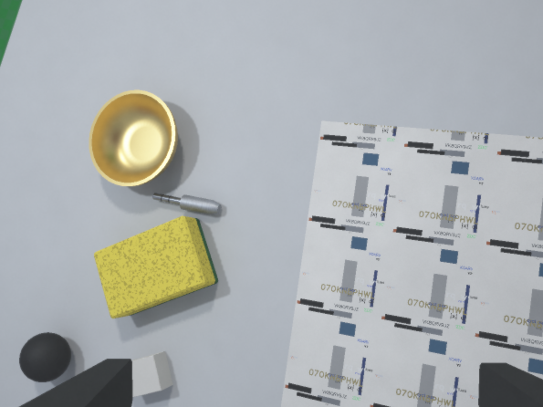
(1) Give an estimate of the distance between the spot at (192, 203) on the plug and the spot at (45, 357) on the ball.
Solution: About 18.2 cm, straight-line.
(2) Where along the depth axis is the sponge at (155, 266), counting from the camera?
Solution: 43.3 cm.
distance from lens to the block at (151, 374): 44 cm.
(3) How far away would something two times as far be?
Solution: That would be 88 cm.
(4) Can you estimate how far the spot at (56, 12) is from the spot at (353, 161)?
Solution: Straight line: 34.6 cm.
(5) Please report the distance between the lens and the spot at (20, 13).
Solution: The depth is 54.7 cm.
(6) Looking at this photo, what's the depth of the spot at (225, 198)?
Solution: 46 cm.
